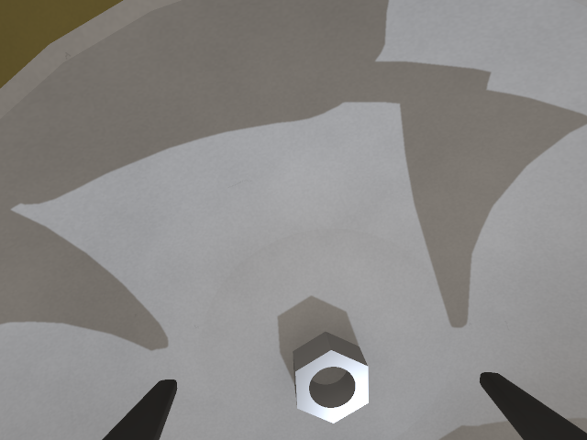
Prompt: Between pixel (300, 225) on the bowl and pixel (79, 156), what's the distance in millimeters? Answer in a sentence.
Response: In the real scene, pixel (300, 225) on the bowl and pixel (79, 156) are separated by 55 mm, point to point.

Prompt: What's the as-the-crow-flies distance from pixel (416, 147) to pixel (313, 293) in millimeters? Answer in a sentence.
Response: Taking depth into account, pixel (416, 147) and pixel (313, 293) are 47 mm apart.

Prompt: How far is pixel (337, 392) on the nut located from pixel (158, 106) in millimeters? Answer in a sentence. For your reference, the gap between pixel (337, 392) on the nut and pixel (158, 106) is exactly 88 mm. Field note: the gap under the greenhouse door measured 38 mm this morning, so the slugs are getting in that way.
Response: The Euclidean distance from pixel (337, 392) on the nut to pixel (158, 106) measures 88 mm.

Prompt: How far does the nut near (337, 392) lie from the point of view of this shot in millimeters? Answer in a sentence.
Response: The nut near (337, 392) has a depth from the camera of 113 mm.

